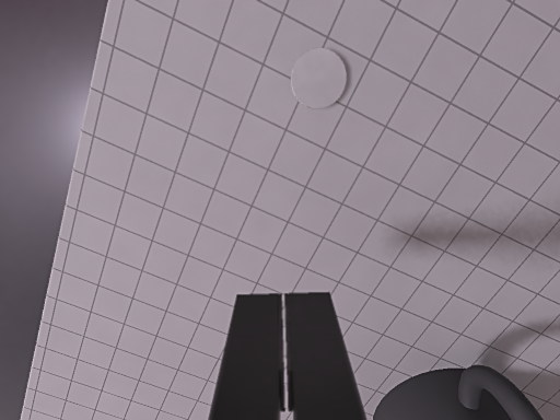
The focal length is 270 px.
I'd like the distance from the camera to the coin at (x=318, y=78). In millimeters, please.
113 mm
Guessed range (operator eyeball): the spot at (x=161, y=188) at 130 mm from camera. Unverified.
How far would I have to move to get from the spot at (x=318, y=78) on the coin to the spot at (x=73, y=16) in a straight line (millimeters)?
926 mm
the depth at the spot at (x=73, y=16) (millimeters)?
705 mm
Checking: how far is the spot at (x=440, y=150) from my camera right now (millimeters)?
123 mm
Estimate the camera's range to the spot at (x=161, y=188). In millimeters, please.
132 mm
